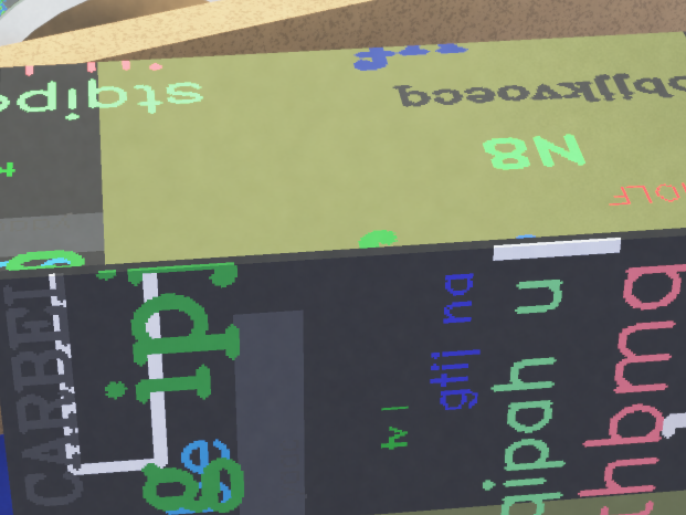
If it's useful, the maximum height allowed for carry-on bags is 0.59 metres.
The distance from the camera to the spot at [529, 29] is 0.38 metres.
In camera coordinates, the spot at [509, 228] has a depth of 0.27 metres.
